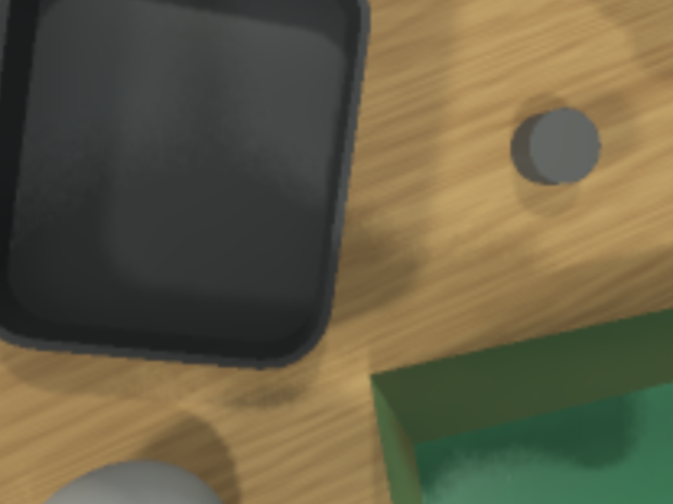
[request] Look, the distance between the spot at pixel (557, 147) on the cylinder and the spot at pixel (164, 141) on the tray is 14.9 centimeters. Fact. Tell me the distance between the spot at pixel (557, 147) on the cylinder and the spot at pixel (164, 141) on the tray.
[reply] 14.9 centimeters
